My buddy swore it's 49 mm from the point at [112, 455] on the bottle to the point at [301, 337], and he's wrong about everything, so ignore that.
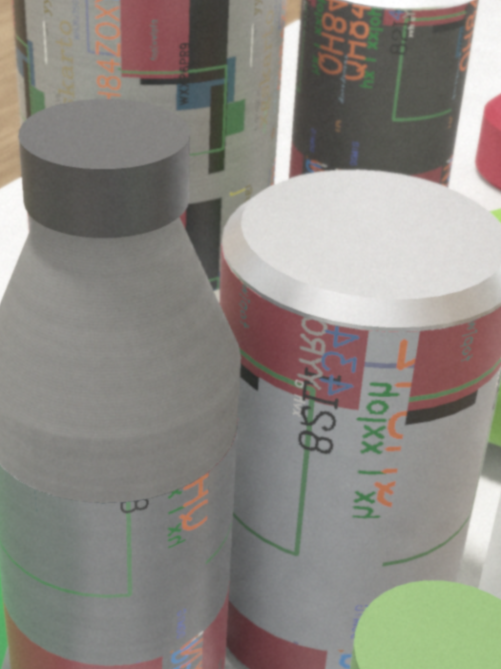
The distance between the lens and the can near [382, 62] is 397 mm.
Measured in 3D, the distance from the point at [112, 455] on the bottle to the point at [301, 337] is 47 mm.
